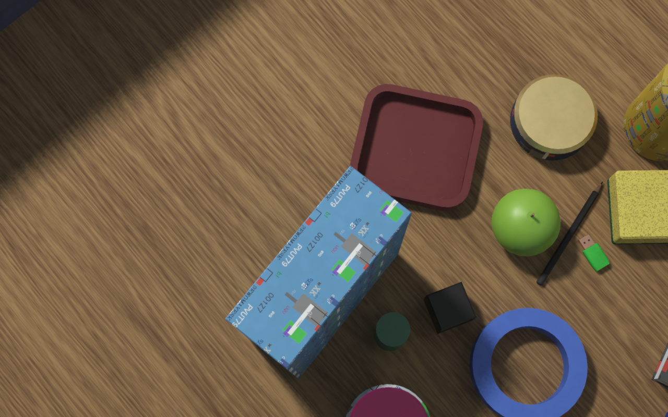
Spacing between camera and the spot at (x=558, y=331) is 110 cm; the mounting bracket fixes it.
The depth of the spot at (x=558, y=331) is 110 cm.
